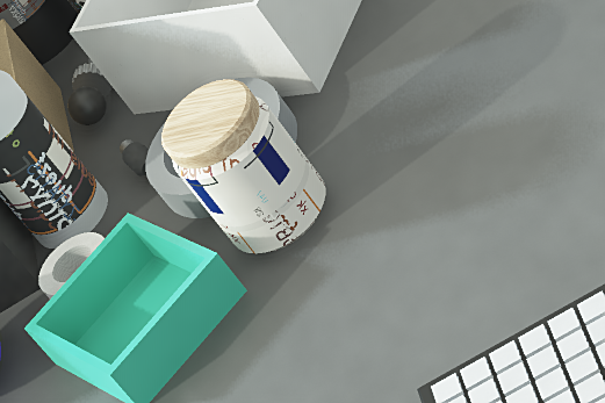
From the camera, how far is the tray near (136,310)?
1.72m
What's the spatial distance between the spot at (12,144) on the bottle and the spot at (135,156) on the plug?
0.1m
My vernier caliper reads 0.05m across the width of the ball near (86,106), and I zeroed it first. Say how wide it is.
0.05m
